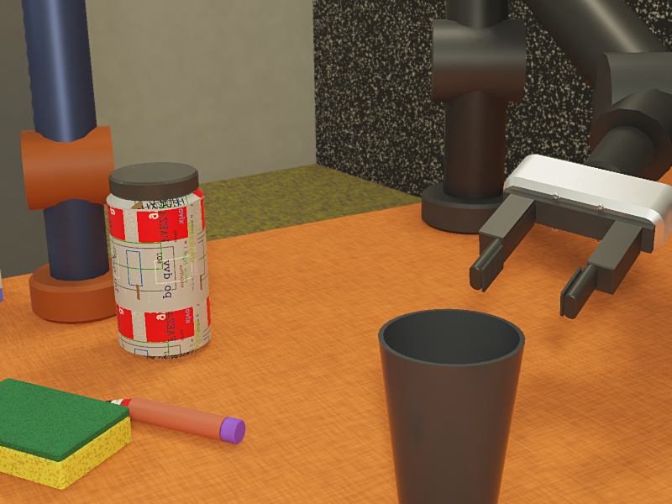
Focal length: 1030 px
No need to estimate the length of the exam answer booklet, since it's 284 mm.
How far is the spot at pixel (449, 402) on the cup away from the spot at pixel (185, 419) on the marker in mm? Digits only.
227
